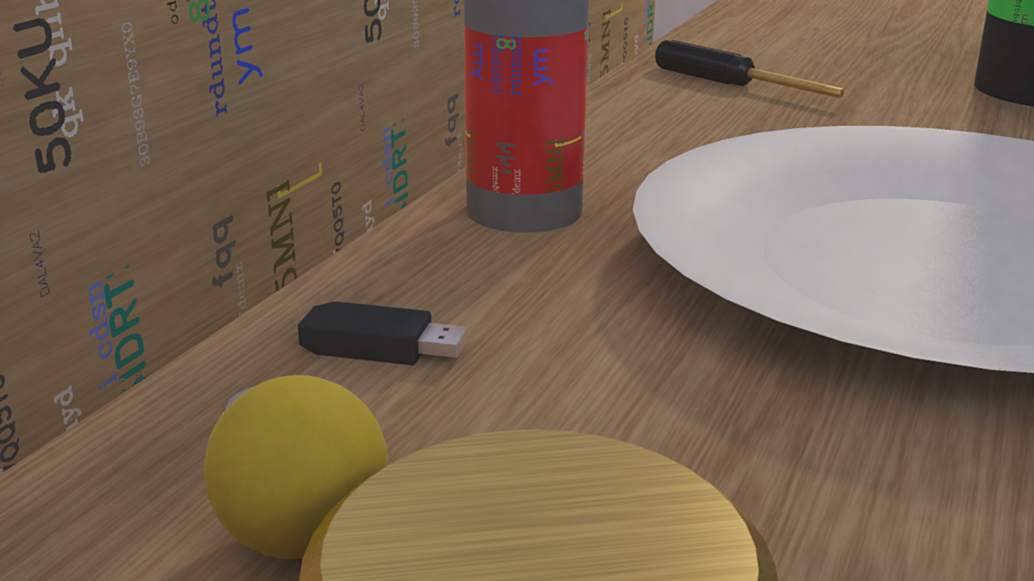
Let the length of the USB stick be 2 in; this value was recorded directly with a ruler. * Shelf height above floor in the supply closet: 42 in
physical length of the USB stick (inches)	2
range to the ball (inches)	9
